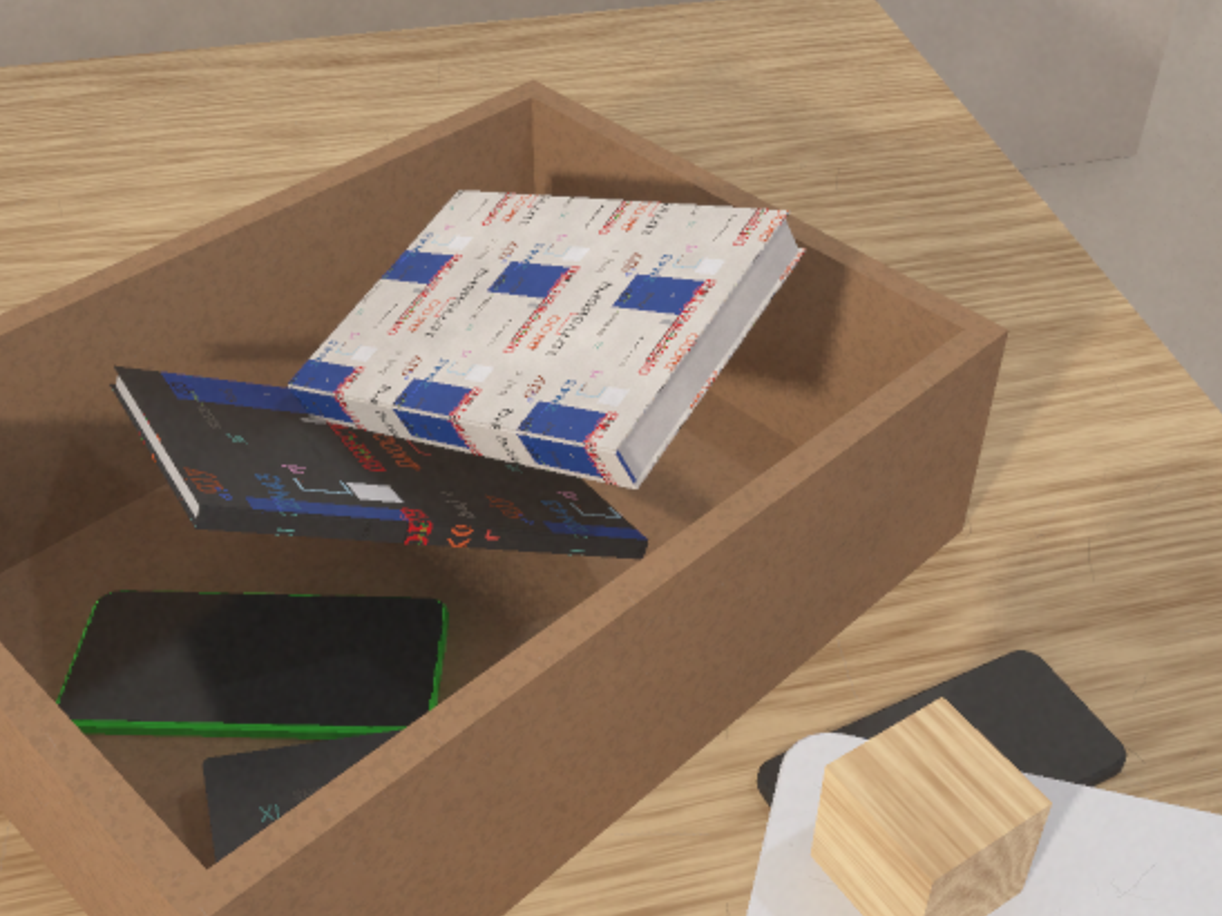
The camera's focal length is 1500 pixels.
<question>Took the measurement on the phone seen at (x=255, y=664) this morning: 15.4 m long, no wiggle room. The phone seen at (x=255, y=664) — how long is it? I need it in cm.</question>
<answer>About 15.4 cm, going by the photo. Is 15.4 m a typo?</answer>
